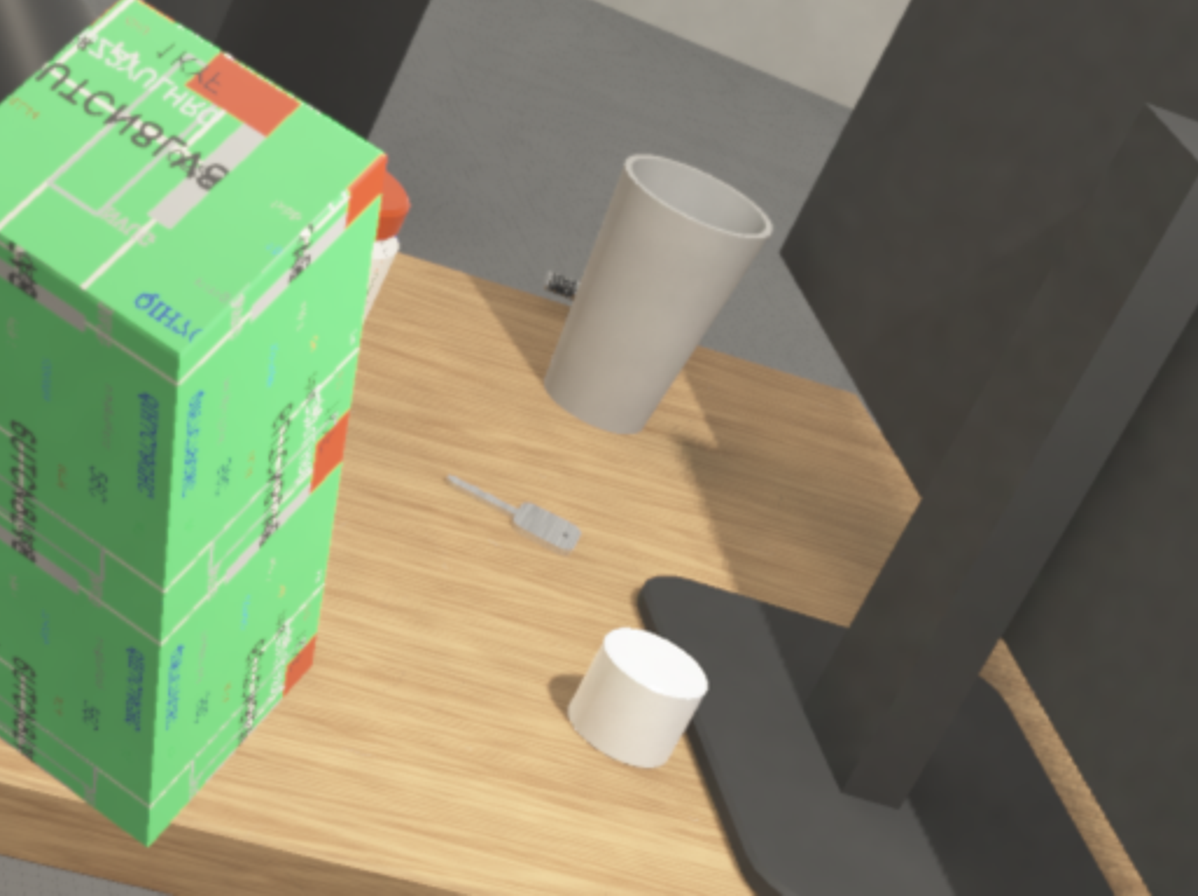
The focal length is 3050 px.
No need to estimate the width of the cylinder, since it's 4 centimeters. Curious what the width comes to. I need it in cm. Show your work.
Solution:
True size: about 4.0 cm (from the question)
No estimate is needed, so the answer is 4.0 cm.
